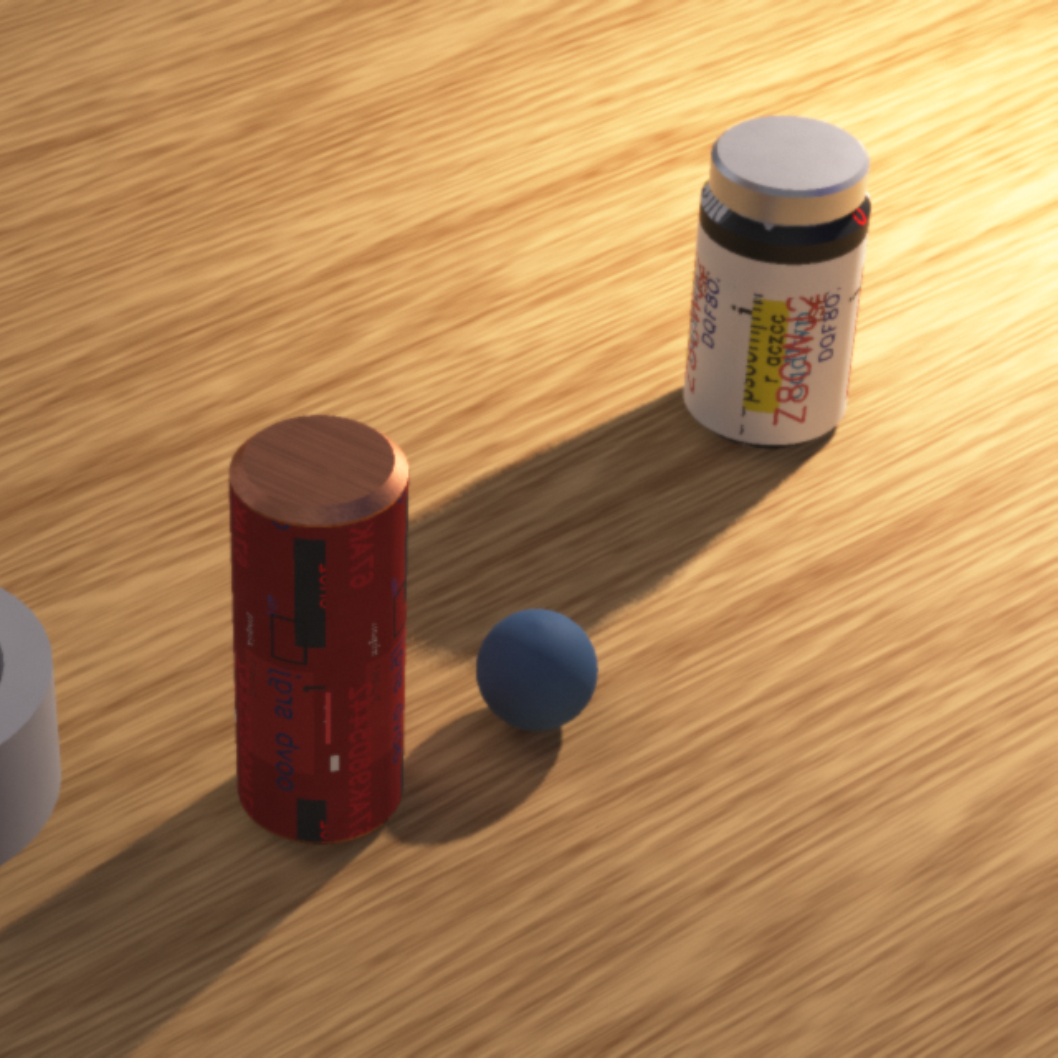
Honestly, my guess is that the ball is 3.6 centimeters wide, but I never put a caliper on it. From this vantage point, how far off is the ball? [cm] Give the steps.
Actual size ≈ 3.9 cm
Endpoints: (476, 670), (597, 670)
Size in pixels = 597 - 476 = 121 px
Focal length ≈ 2980 px
Depth = focal length · actual size / size in pixels = 2980 · 3.9 / 121 = 96.0 cm
